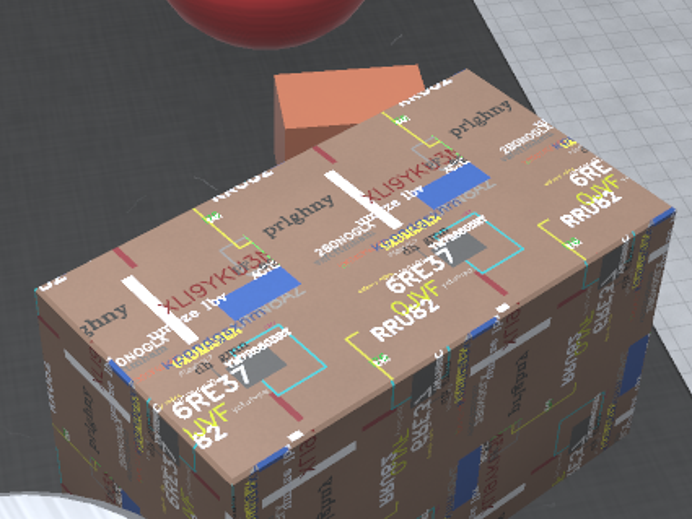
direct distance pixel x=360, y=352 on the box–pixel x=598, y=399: 8.9 centimetres
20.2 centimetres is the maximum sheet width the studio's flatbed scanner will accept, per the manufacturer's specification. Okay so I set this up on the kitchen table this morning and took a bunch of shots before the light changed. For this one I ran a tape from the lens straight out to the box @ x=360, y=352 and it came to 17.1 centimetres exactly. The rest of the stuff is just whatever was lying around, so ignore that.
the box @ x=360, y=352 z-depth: 17.1 centimetres
